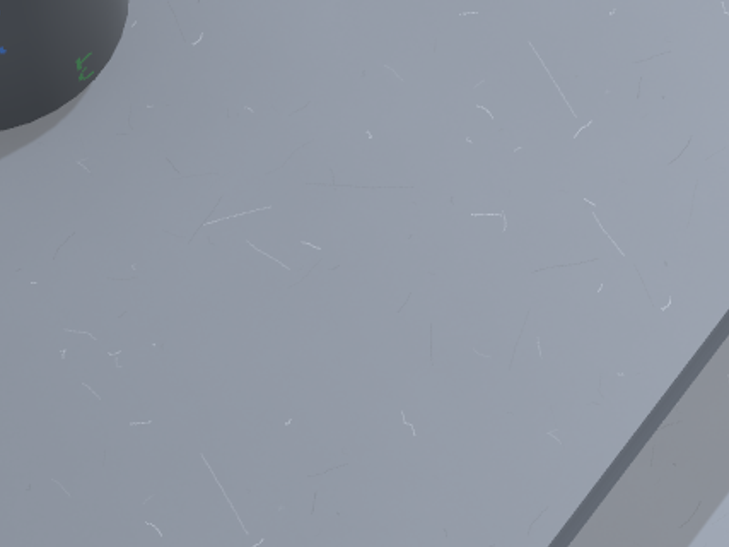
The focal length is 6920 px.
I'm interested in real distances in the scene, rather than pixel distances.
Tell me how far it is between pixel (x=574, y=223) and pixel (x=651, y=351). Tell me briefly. Just about 0.1 ft.
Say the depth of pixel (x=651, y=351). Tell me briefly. Depth: 4.3 ft.
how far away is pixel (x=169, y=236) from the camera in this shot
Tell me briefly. Depth: 4.3 ft.
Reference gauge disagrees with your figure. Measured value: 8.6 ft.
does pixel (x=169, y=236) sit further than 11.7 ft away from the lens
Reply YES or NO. NO
